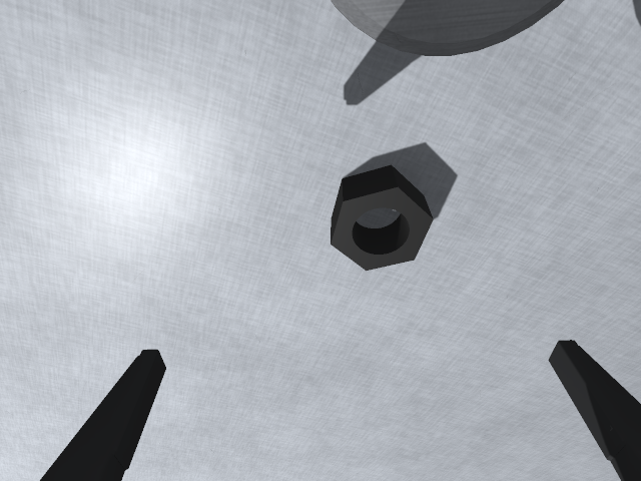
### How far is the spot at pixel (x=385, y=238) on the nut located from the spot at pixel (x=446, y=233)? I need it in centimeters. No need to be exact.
Measured point to point, the spot at pixel (x=385, y=238) on the nut and the spot at pixel (x=446, y=233) are 3 cm apart.

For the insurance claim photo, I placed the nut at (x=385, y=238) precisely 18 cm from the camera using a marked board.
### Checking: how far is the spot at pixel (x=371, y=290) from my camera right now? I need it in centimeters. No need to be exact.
Along the camera's viewing axis, the spot at pixel (x=371, y=290) is 21 cm out.

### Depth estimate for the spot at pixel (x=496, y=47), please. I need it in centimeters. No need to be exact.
The depth at the spot at pixel (x=496, y=47) is 14 cm.

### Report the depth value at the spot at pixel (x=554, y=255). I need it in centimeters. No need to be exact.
Along the camera's viewing axis, the spot at pixel (x=554, y=255) is 20 cm out.

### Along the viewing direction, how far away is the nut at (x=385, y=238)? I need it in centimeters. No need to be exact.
The camera sees the nut at (x=385, y=238) at a depth of 18 cm.

